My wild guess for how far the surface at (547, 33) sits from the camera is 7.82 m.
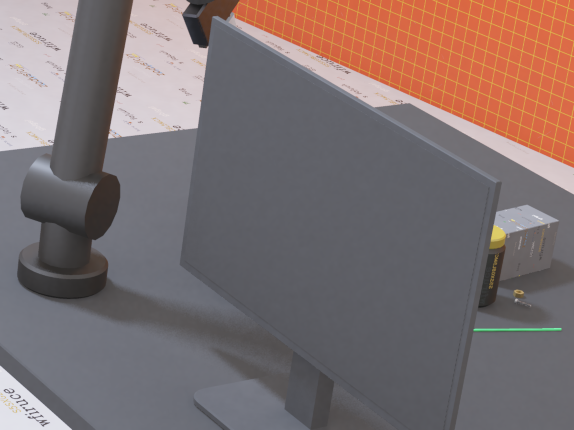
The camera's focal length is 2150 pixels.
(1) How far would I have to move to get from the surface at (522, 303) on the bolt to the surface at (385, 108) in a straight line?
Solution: 0.79 m
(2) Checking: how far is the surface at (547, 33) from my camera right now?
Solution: 5.69 m
